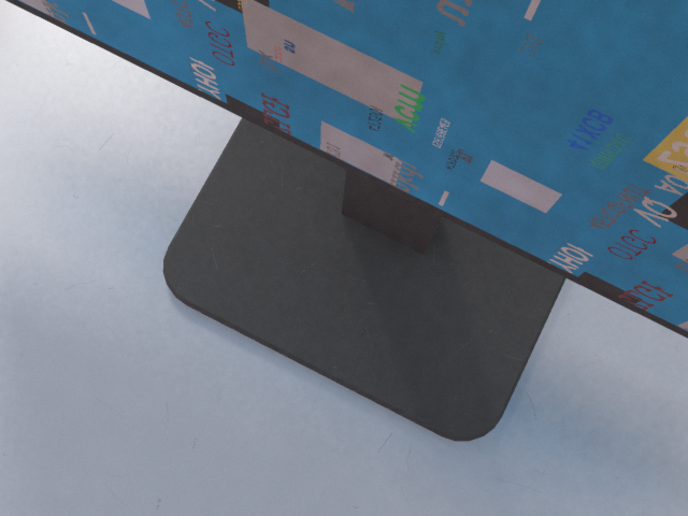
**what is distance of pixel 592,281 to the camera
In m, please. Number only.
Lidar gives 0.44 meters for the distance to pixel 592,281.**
0.44

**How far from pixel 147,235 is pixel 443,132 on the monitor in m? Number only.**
0.27

